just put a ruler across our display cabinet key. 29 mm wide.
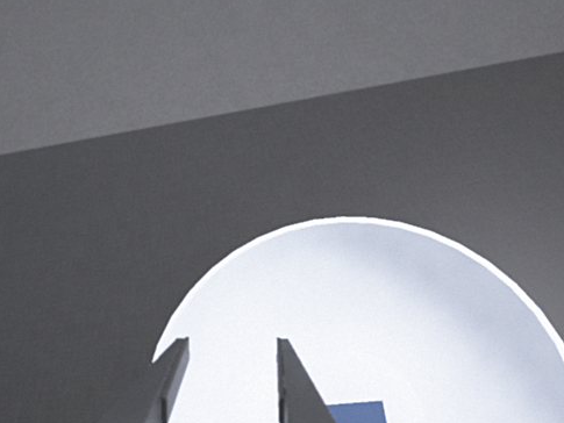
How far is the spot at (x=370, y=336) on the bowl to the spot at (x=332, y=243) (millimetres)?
55 mm.
